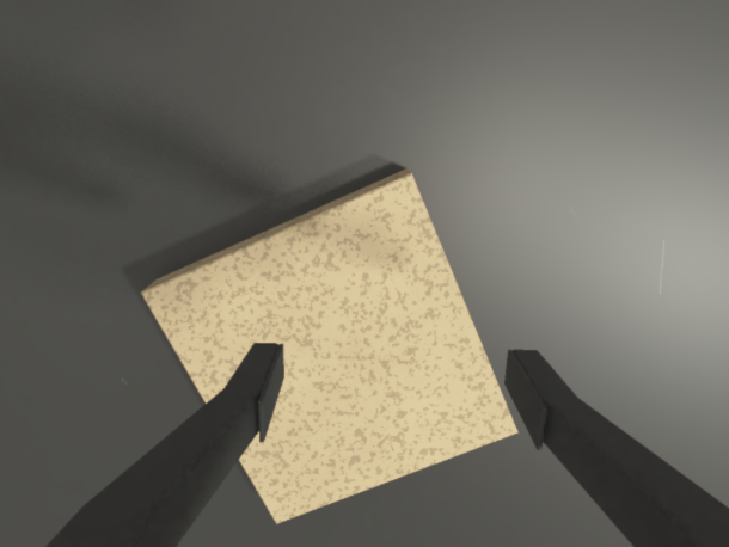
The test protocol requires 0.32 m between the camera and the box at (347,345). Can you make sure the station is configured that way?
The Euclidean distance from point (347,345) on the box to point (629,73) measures 0.182 m.
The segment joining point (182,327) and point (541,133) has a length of 0.194 m.
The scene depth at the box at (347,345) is 0.263 m.
